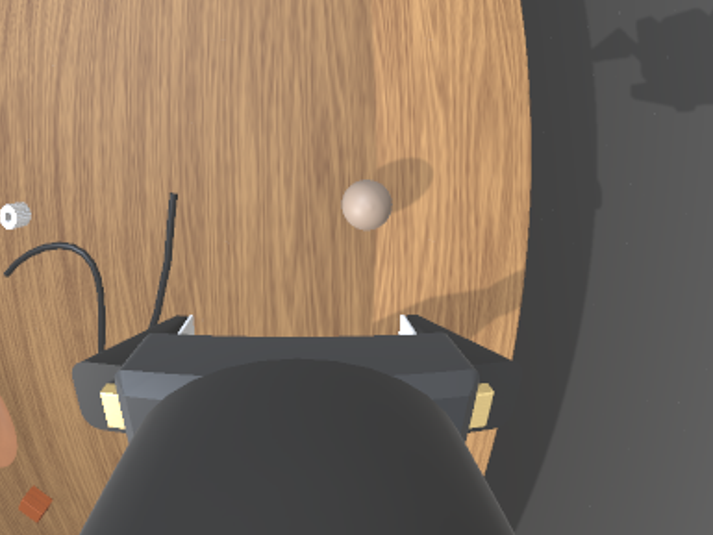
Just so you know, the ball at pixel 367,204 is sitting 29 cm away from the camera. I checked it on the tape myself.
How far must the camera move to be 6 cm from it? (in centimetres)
23 cm

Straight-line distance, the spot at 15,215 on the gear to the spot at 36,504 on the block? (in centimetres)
~39 cm

